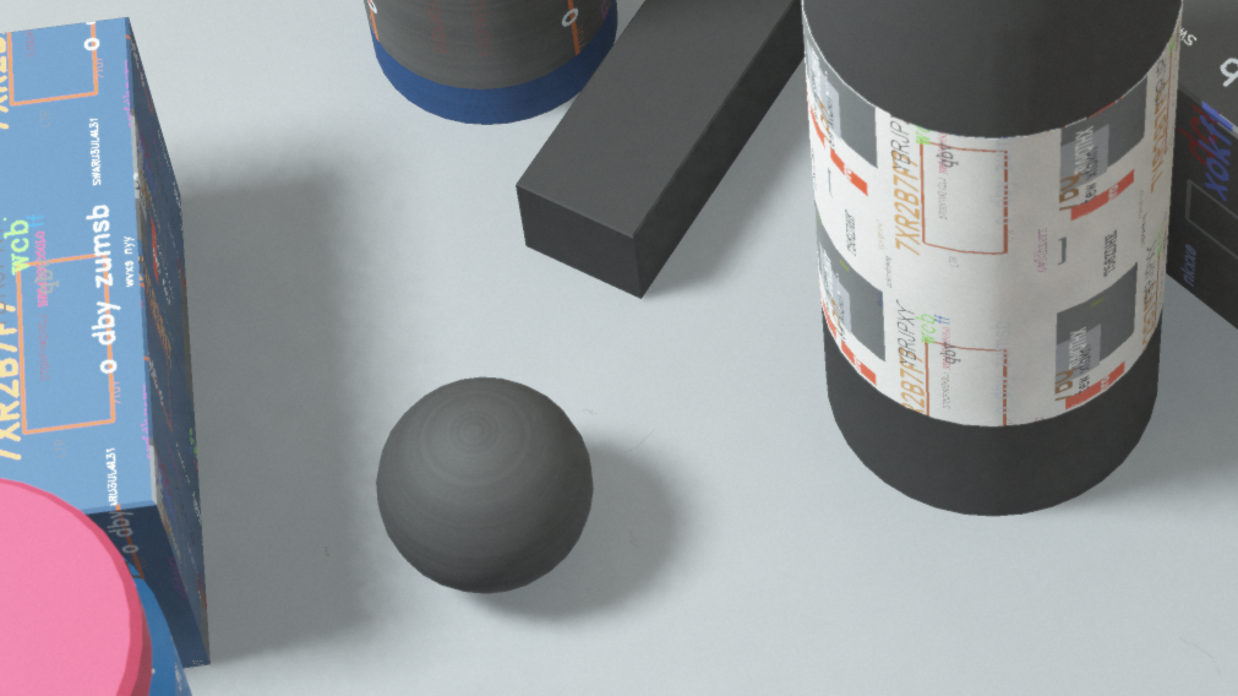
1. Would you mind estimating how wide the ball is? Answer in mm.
46mm
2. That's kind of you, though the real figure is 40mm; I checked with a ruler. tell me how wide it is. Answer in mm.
40mm
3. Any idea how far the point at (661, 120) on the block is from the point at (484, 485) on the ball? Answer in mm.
97mm
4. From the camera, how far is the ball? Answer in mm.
787mm
